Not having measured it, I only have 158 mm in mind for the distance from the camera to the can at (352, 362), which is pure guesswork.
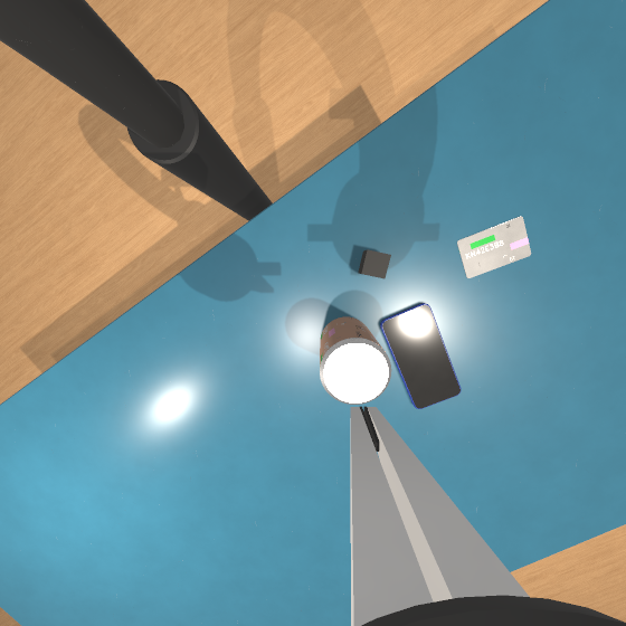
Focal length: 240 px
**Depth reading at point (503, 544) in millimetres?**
About 412 mm from the camera.

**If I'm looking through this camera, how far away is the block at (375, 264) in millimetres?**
301 mm.

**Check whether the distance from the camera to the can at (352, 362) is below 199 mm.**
no

